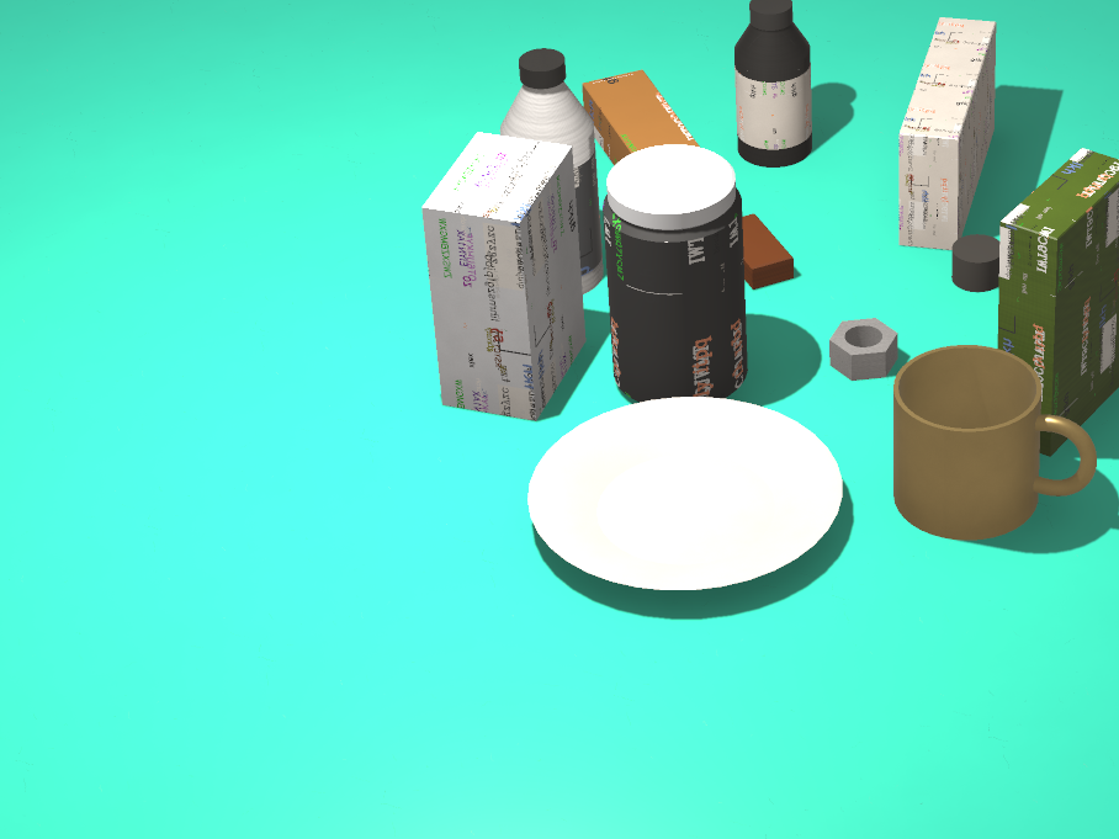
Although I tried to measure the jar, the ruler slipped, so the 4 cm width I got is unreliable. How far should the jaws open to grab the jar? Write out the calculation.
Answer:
Distance from the camera ≈ 197.2 cm
Opposite edges: (608, 275), (743, 269)
Size in the image = √((743 - 608)² + (275 - 269)²) = 135 px
Focal length ≈ 3180 px
True size = distance from the camera × size in the image / focal length = 197.2 × 135 / 3180 = 8.4 cm
